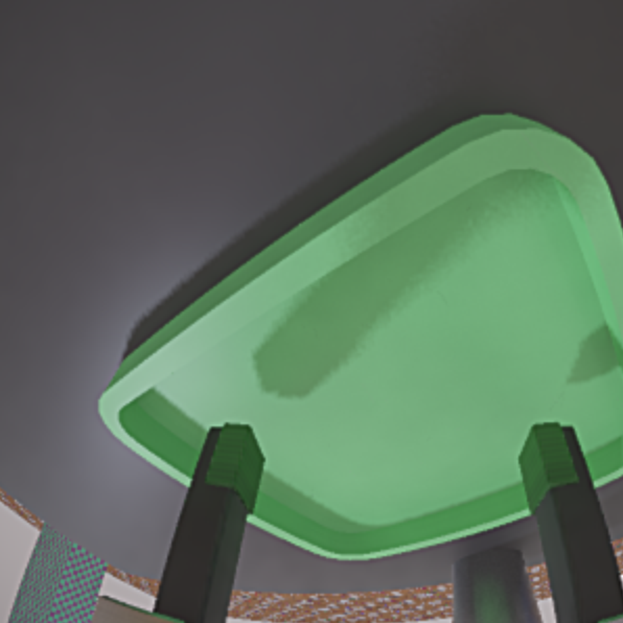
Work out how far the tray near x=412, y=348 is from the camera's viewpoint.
11 cm.

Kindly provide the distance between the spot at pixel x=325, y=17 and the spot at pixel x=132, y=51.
5 cm.

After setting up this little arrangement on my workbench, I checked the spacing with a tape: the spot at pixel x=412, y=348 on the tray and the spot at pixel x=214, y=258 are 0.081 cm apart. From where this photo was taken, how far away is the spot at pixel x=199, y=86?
8 cm.

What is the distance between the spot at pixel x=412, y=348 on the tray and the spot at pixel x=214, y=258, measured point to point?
It looks closer to 6 cm, so I'd double-check that 0.081 cm.

